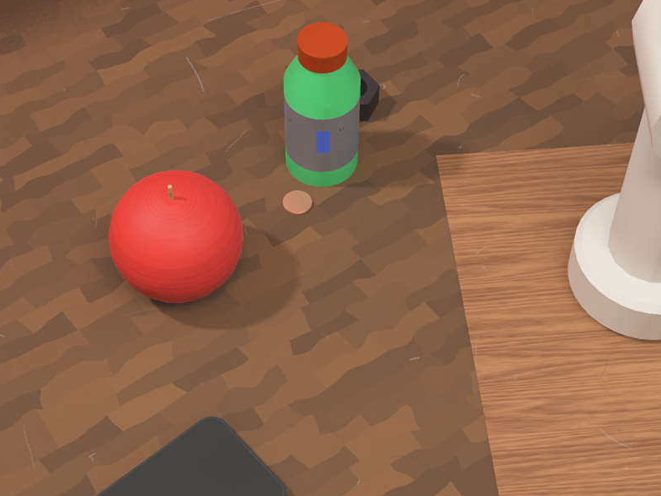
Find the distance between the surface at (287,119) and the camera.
~0.839 m.
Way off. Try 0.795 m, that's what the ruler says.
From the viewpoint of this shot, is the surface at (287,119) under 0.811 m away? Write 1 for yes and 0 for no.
1
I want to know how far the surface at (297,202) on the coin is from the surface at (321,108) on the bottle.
~0.072 m.
